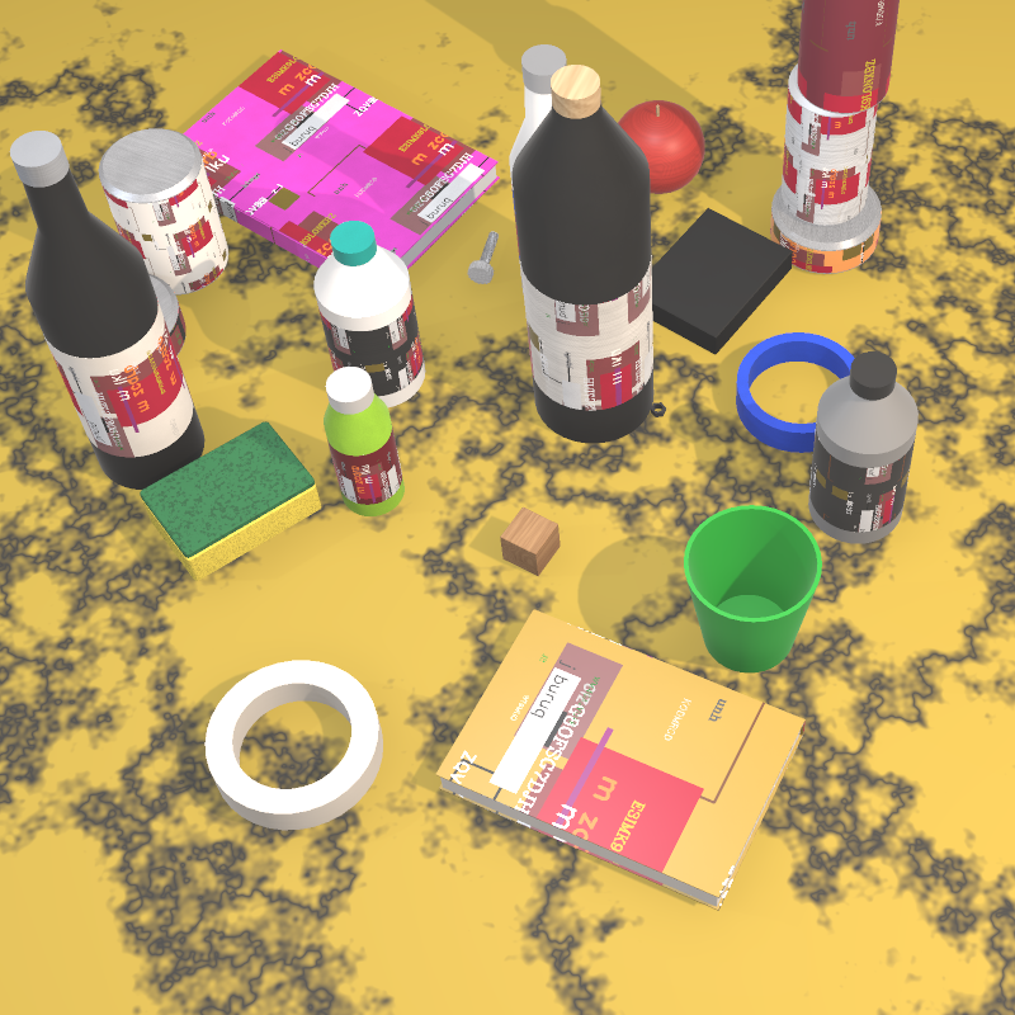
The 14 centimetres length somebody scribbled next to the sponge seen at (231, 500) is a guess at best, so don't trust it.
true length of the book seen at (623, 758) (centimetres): 20
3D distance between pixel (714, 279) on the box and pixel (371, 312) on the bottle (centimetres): 27
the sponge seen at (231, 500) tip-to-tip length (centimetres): 11
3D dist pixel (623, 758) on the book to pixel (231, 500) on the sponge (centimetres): 33
